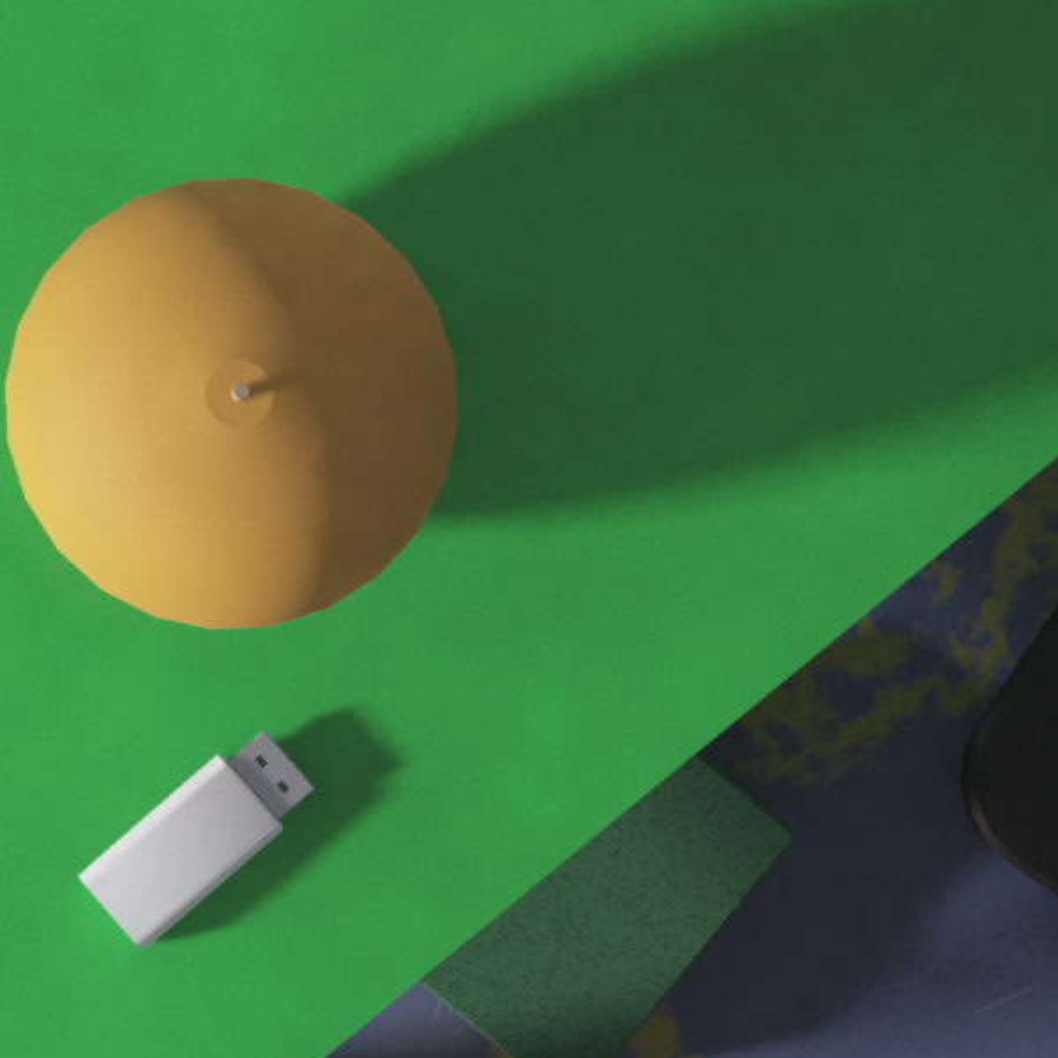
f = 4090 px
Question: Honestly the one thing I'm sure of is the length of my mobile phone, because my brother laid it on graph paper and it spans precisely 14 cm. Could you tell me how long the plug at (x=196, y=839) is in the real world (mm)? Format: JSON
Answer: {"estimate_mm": 43}

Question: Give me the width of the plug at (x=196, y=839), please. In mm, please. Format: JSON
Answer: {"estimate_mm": 18}

